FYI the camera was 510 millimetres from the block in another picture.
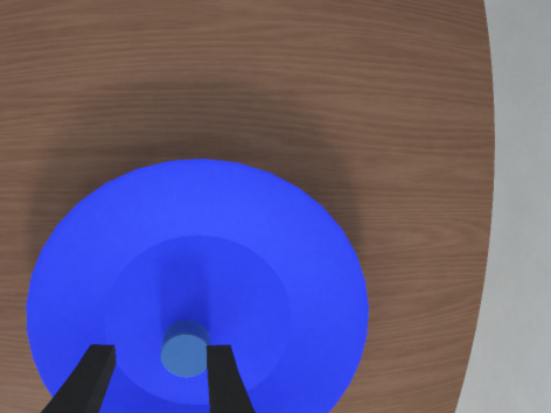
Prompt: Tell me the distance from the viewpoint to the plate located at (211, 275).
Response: around 229 millimetres

